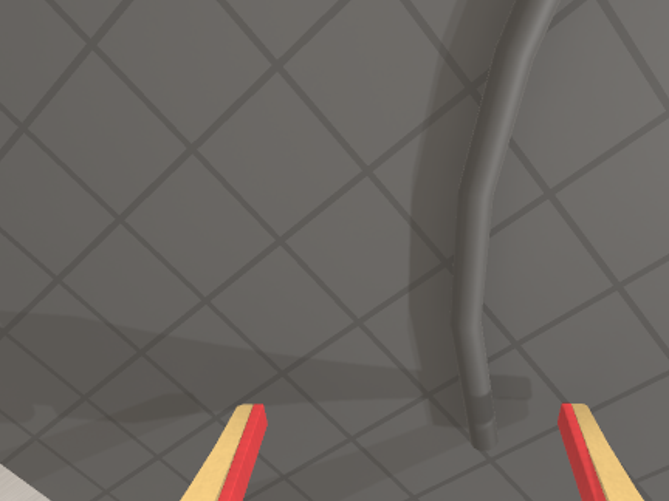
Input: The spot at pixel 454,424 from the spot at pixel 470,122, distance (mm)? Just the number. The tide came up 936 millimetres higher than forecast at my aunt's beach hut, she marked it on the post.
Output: 74
